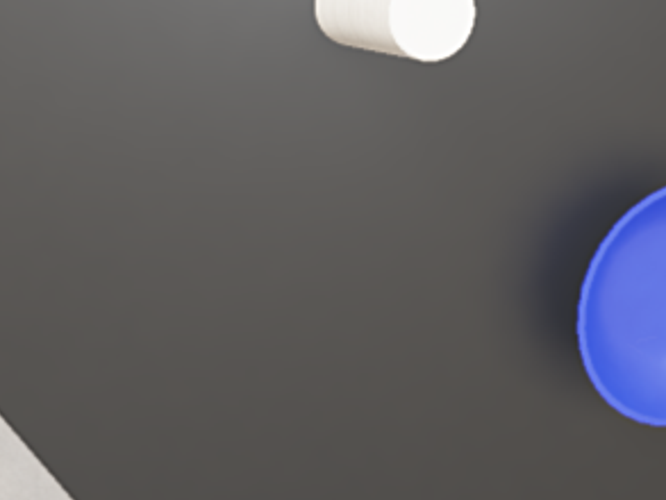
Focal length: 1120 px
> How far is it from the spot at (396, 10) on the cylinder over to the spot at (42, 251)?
6.9 inches
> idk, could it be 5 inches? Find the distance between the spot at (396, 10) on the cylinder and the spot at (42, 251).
6.9 inches
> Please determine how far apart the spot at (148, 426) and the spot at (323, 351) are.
3.3 inches
